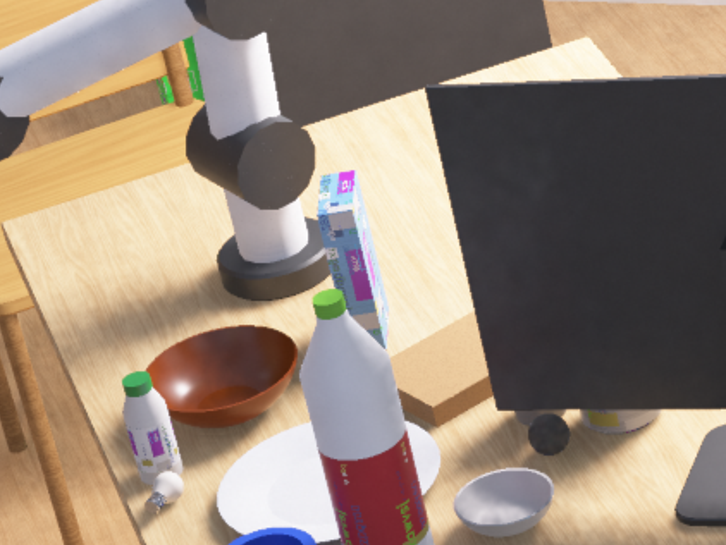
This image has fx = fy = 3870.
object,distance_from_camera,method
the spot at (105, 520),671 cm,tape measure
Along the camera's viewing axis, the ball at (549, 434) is 465 cm out.
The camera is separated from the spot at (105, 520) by 671 cm.
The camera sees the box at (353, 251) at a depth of 490 cm.
